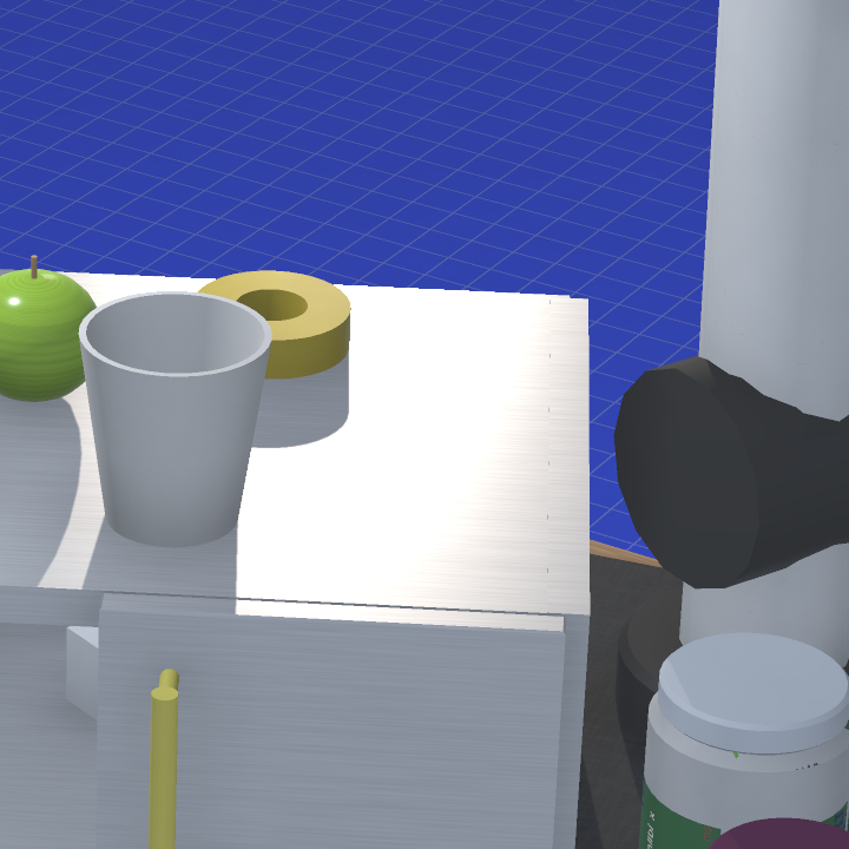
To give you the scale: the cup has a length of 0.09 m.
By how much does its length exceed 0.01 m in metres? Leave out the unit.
0.08

